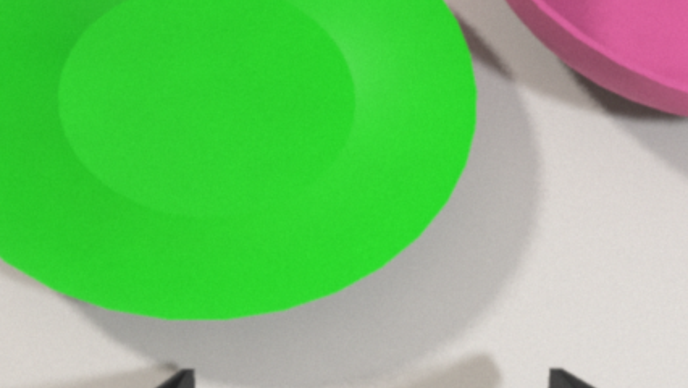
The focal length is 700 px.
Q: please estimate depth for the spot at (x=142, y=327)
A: Approx. 0.189 m.
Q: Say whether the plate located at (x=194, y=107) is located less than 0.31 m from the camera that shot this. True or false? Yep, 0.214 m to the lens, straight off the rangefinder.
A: True.
